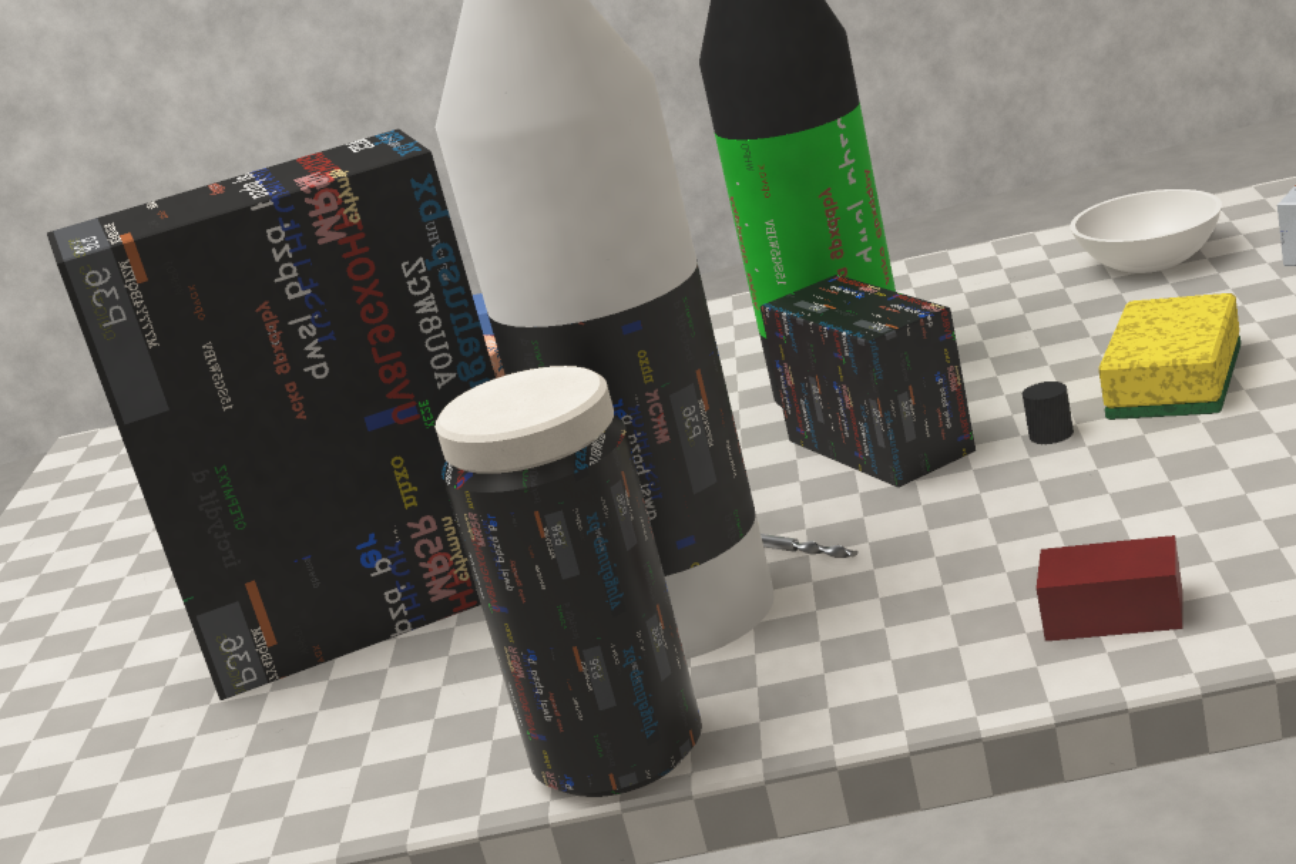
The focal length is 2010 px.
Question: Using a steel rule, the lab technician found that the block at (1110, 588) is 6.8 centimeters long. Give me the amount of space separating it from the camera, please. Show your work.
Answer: True size ≈ 6.8 cm, as given
Edge pixels: (1036, 596), (1181, 581)
Size in the image = √((1181 − 1036)² + (596 − 581)²) = 146 px
Distance = focal length × true size ÷ size in the image = 2010 × 6.8 ÷ 146 = 93.6 cm
